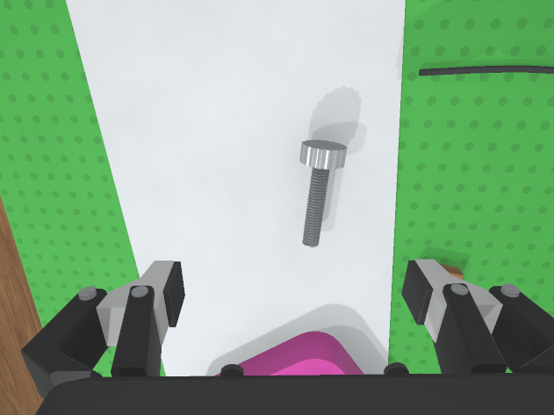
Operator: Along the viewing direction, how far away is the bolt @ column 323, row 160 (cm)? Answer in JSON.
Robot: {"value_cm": 22.3}
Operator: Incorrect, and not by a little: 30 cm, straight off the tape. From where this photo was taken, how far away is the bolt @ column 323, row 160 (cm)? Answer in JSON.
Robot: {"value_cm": 30}
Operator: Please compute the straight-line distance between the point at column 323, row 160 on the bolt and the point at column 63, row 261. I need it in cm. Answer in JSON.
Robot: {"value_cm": 31.4}
